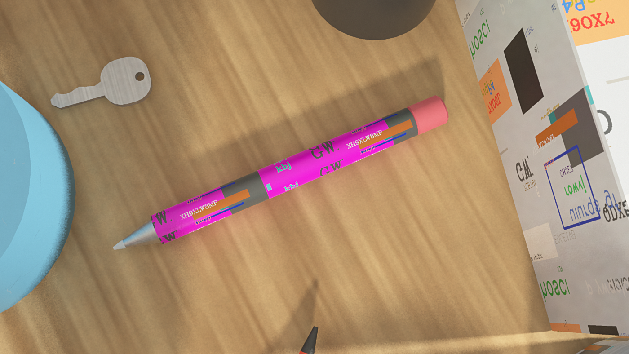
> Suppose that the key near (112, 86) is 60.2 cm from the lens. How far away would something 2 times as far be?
120.4 cm
